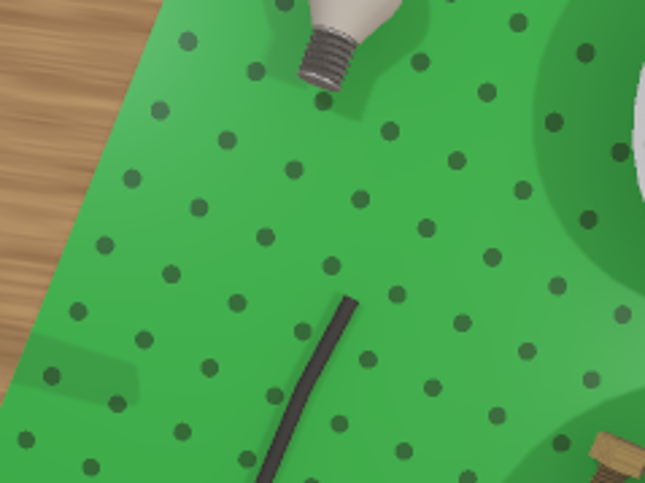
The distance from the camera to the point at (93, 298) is 26.9 cm.
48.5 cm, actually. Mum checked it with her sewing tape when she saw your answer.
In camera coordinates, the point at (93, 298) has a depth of 48.5 cm.
